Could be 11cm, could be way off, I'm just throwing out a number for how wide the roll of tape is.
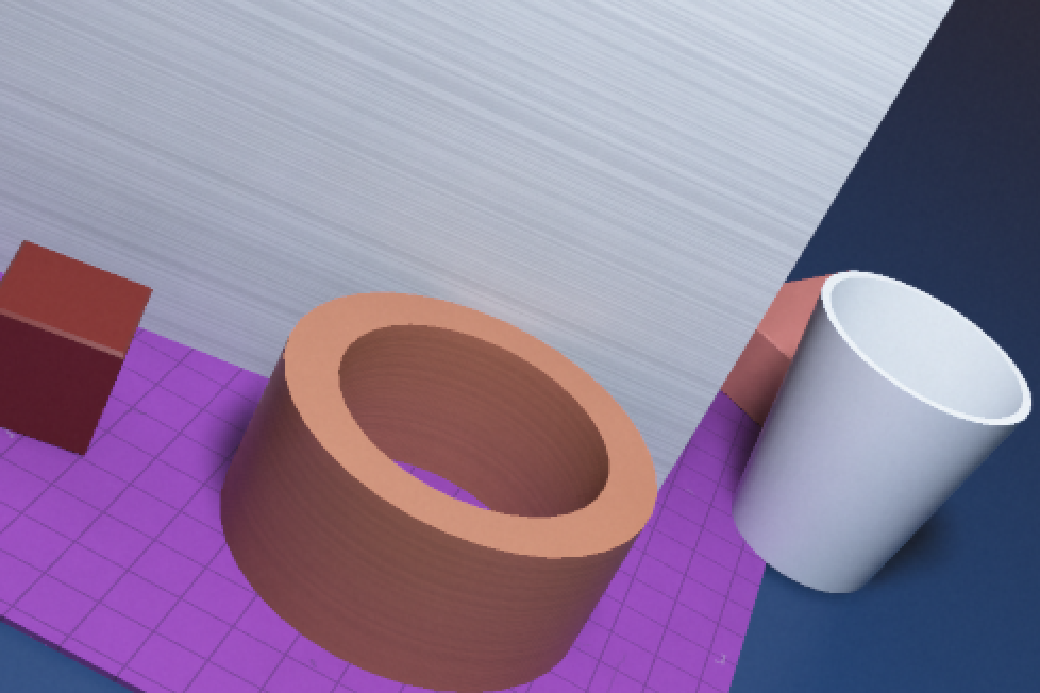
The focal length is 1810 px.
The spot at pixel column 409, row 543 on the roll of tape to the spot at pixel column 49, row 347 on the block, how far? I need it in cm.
10.2cm

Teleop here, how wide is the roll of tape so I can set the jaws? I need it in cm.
9.9cm

